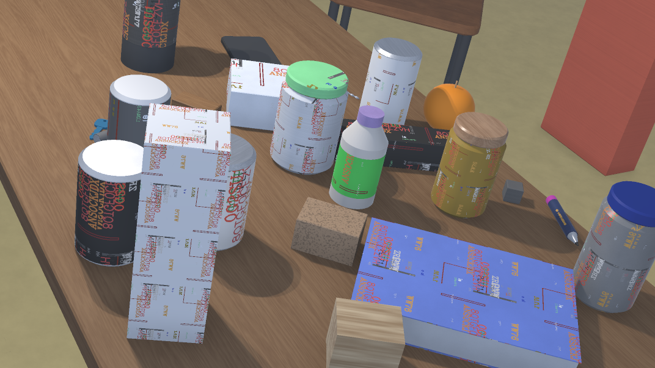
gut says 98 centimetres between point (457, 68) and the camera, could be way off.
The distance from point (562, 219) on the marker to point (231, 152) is 45 centimetres.
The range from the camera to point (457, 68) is 256 centimetres.
